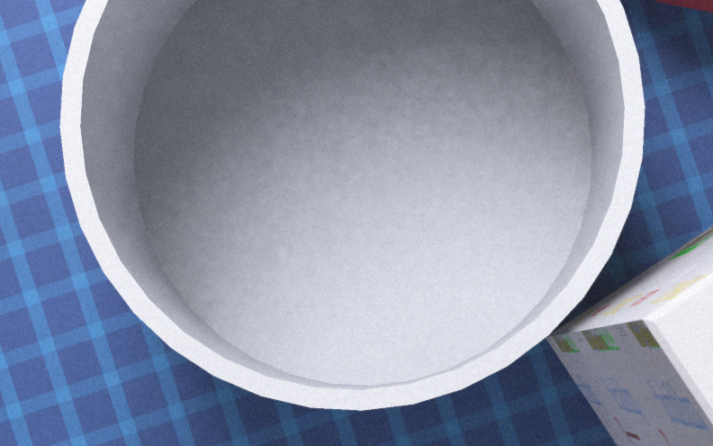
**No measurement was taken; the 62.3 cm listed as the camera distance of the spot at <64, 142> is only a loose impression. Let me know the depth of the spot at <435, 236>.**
59 cm.

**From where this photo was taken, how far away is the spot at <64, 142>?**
49.8 cm.

